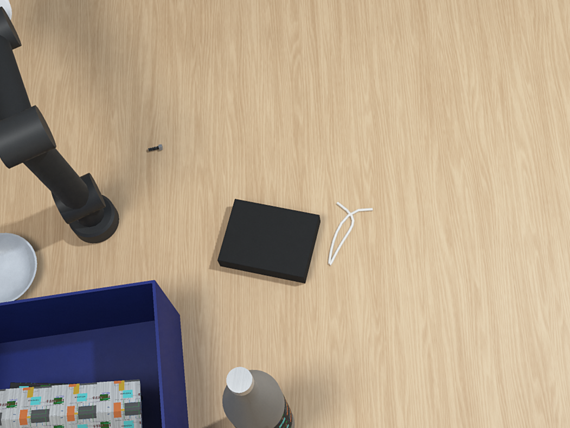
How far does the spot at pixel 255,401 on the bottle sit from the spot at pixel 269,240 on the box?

352 millimetres.

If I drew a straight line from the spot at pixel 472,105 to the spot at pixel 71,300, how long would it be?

703 millimetres.

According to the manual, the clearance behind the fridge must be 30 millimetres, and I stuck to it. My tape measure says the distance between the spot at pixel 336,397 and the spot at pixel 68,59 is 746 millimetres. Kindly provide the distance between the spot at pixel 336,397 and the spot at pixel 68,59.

746 millimetres.

